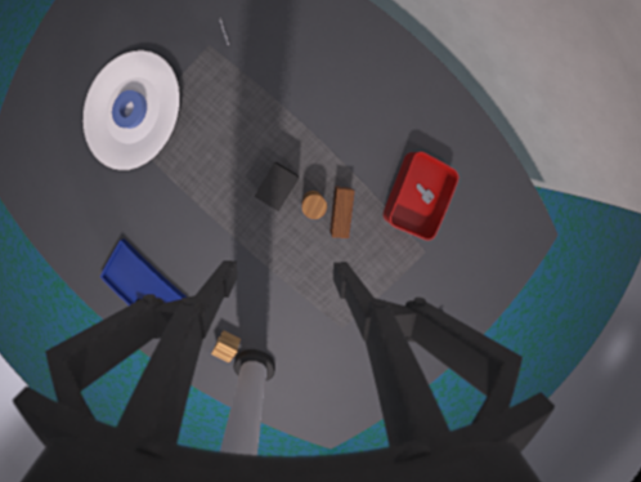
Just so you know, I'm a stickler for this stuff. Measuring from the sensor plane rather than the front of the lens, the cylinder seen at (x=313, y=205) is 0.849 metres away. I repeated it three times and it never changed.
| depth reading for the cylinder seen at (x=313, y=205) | 0.849 metres |
